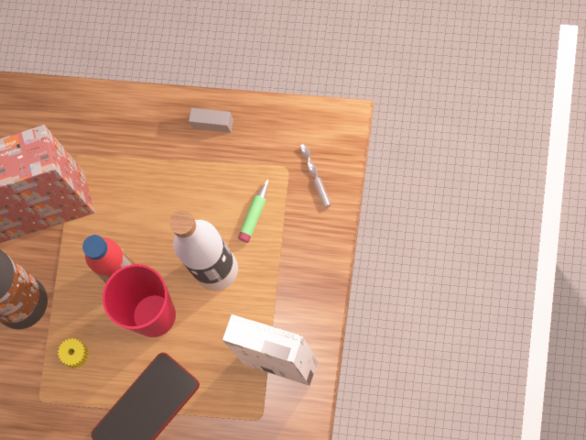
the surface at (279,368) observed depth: 2 meters.
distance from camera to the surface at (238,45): 3.12 meters.
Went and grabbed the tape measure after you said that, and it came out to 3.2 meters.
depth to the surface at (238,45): 3.2 meters.
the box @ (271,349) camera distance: 1.96 meters.
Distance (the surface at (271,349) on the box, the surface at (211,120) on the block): 0.4 meters.
